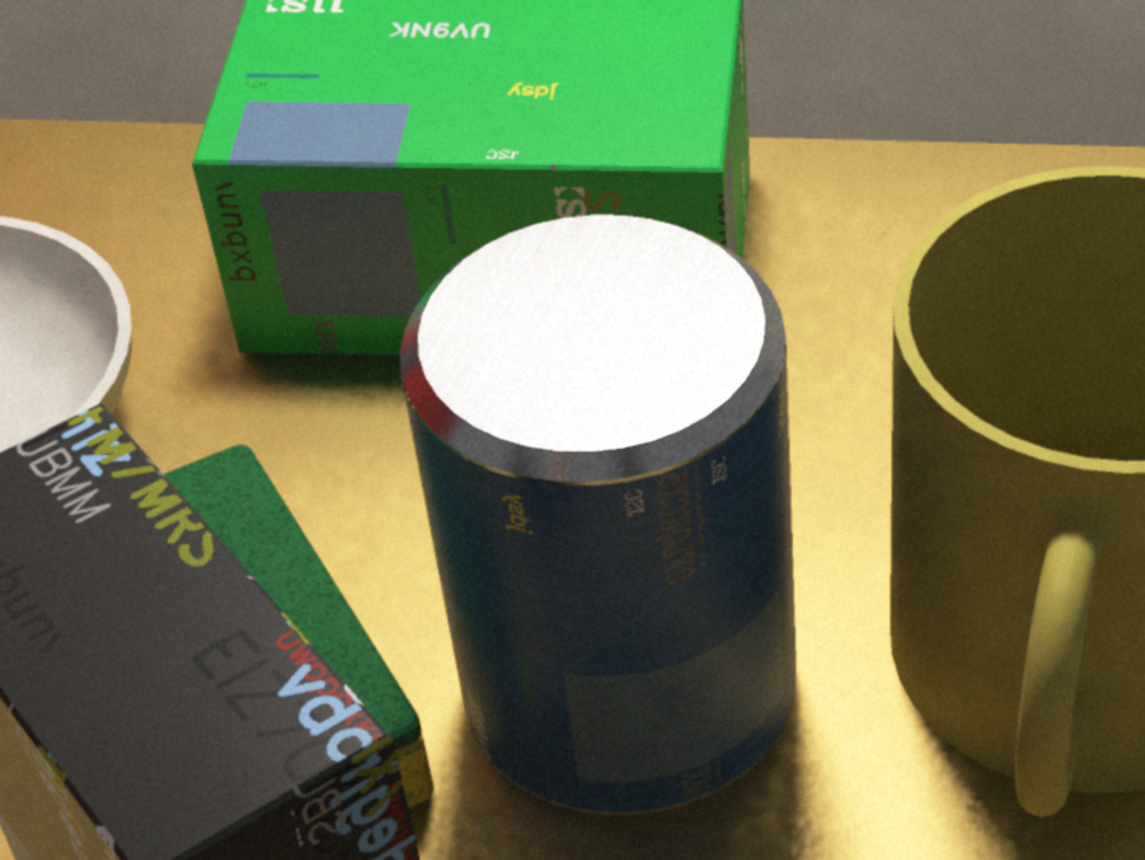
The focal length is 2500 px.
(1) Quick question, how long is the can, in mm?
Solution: 126
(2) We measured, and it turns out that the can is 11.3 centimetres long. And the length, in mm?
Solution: 113
